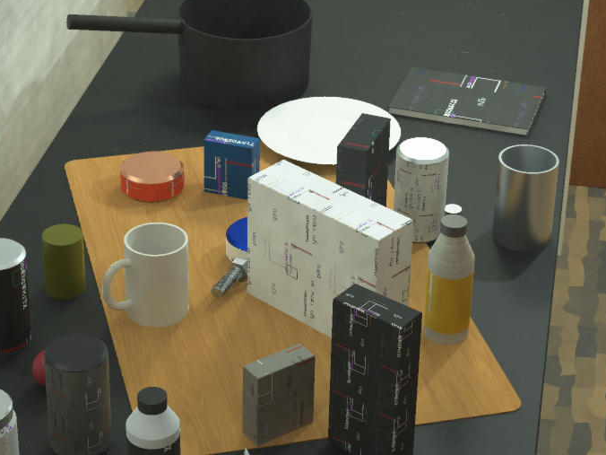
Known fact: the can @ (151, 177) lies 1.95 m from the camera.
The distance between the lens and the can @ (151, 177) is 1.95 m.
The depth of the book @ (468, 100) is 2.17 m.
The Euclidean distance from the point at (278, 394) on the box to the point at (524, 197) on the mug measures 0.42 m.
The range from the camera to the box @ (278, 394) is 1.58 m.
